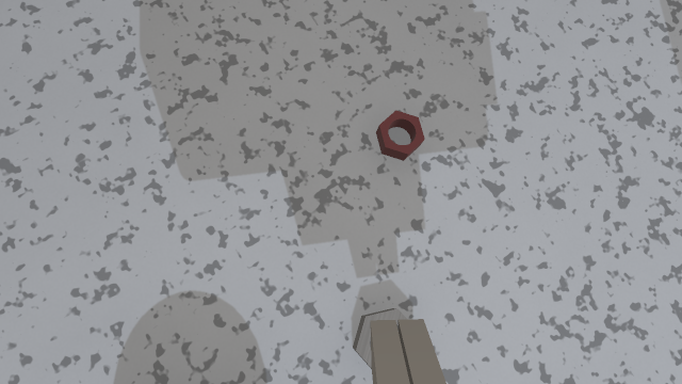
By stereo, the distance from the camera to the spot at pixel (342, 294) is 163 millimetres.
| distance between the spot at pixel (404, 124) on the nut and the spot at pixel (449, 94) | 26 millimetres. |
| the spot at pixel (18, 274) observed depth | 155 millimetres. |
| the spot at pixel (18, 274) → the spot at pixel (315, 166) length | 109 millimetres. |
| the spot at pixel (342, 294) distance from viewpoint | 163 millimetres. |
